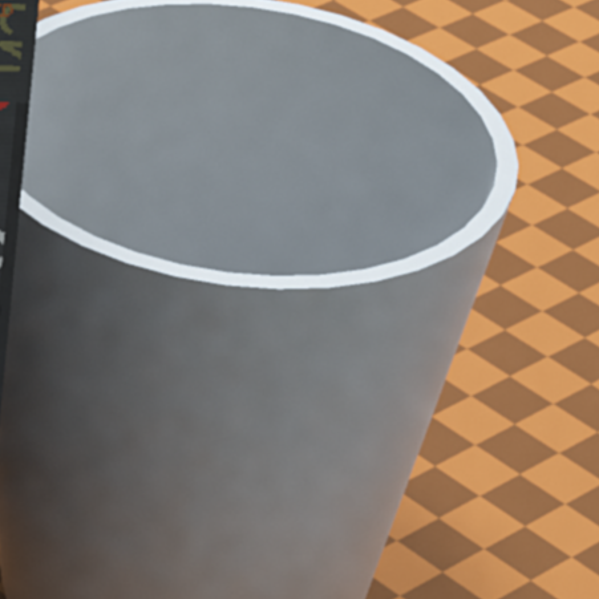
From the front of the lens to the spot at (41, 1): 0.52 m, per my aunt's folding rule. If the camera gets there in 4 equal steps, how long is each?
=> 0.13 m.
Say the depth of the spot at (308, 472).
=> 0.375 m.
